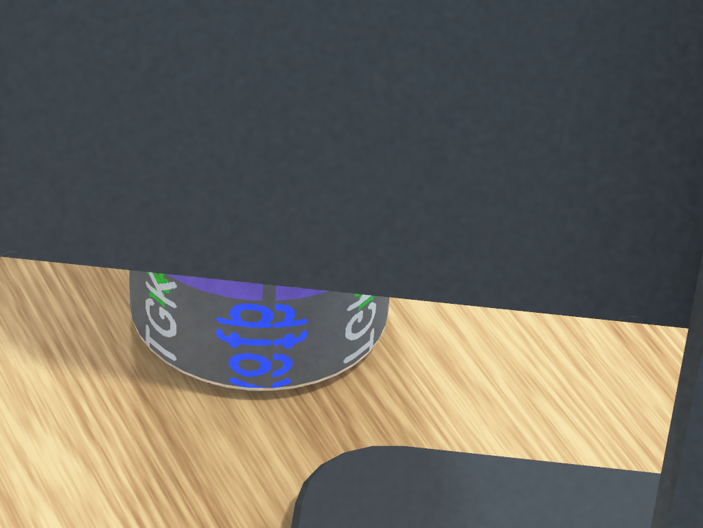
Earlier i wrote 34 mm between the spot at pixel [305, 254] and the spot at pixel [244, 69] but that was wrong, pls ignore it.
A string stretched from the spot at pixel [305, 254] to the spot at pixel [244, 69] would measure 45 mm.
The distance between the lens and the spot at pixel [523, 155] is 441 mm.
